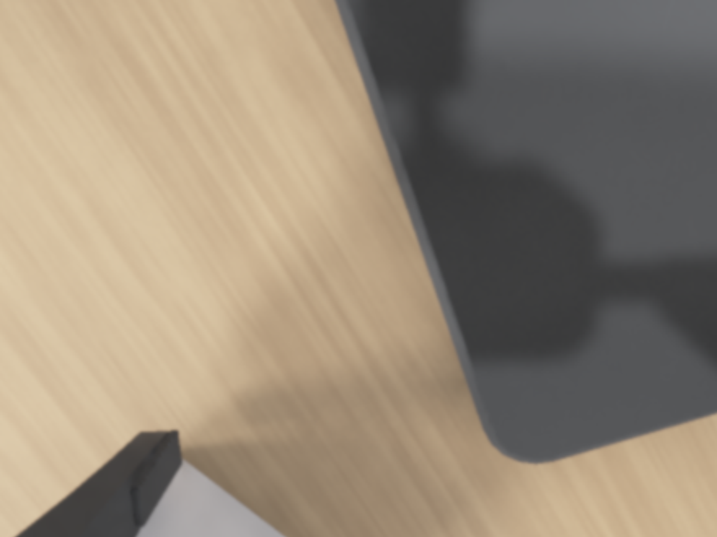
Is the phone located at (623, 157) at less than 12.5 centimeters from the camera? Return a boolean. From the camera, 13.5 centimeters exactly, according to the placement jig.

false

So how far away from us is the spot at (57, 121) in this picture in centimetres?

15 centimeters

